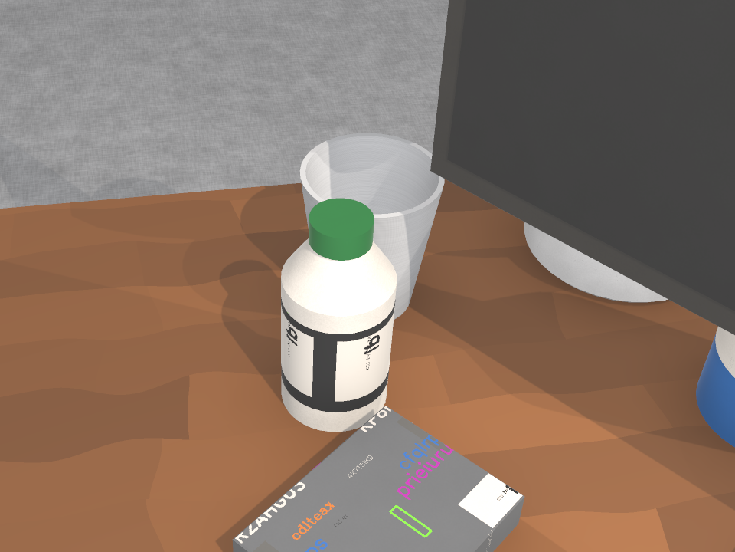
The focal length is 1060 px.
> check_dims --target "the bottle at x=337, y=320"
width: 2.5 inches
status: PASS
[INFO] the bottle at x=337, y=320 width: 2.5 inches
